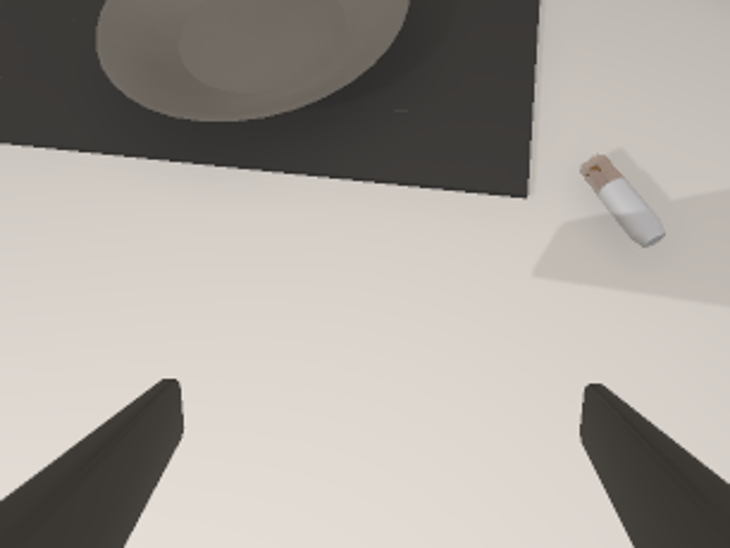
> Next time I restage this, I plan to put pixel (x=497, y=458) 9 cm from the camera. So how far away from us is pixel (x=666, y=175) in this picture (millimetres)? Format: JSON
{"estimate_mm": 240}
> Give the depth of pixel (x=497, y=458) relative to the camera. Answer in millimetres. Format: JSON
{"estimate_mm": 198}
